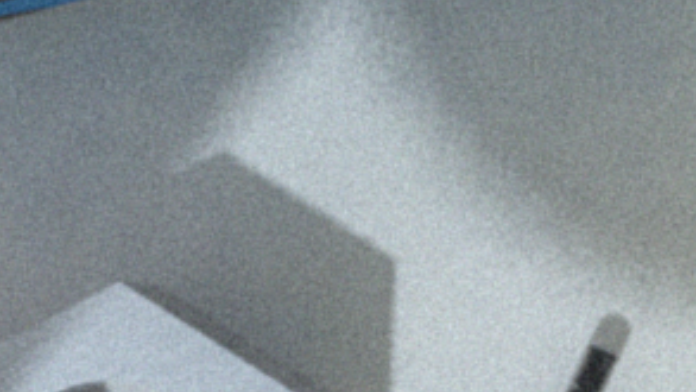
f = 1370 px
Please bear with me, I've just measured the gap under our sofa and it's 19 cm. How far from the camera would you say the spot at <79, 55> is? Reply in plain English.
About 16 cm from the camera.
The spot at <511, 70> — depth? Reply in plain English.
Its depth is about 16 cm.
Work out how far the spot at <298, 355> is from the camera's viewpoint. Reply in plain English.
It's 16 cm away.
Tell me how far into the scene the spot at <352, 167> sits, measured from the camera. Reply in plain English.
About 16 cm from the camera.
